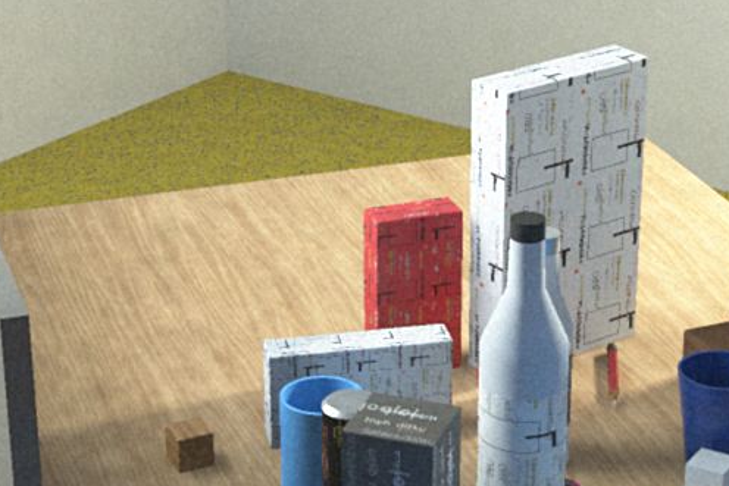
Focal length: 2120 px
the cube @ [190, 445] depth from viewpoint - 2 m
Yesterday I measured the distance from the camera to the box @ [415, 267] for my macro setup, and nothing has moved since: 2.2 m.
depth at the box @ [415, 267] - 2.2 m
